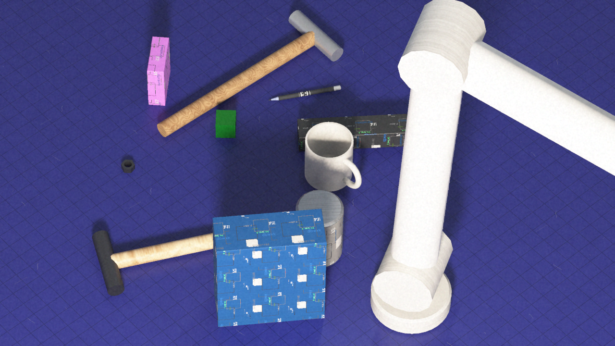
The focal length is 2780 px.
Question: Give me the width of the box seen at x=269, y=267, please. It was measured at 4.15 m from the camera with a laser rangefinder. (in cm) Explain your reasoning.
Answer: Distance from the camera = 415.0 cm (your figure)
Edge pixels: (214, 272), (326, 263)
Size in the image = √((326 − 214)² + (272 − 263)²) = 112 px
True size = distance from the camera × size in the image / focal length = 415.0 × 112 / 2780 = 16.7 cm
